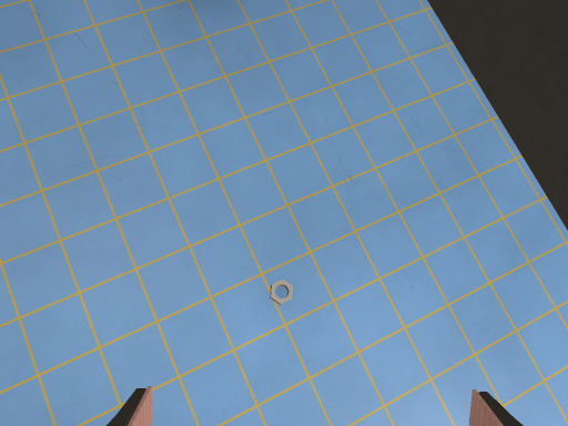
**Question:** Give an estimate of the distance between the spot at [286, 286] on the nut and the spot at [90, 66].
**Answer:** 14.5 cm

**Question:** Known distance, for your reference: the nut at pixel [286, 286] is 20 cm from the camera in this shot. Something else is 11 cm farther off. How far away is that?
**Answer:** 31 cm

